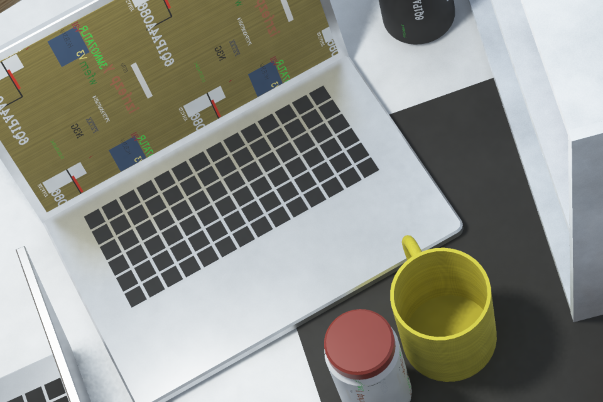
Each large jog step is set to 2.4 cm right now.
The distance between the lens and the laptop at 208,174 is 141.9 cm.
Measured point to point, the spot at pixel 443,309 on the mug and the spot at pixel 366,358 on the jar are 16.2 cm apart.
